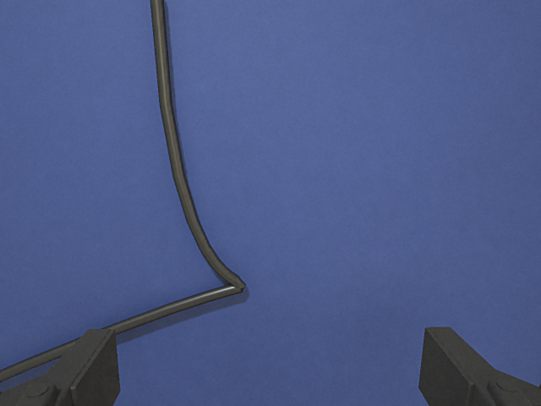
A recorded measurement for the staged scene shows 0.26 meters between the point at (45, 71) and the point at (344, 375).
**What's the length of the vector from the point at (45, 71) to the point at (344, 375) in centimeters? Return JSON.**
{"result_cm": 26}

